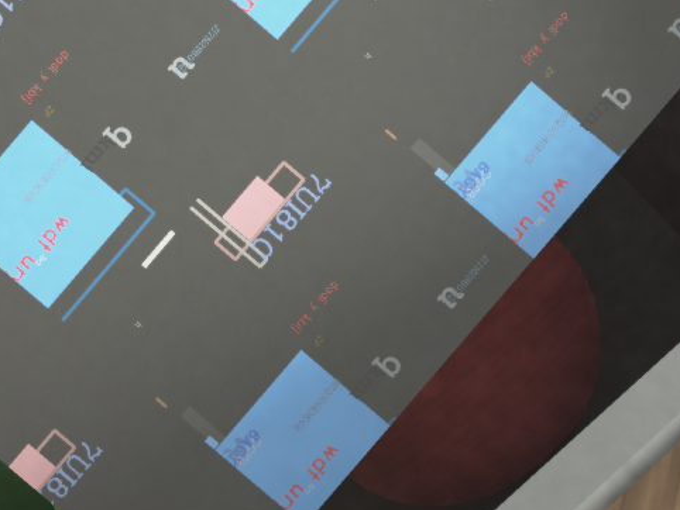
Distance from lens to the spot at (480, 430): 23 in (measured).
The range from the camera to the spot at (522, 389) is 23 in.
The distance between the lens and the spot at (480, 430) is 23 in.
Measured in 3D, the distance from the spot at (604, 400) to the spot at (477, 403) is 4 in.
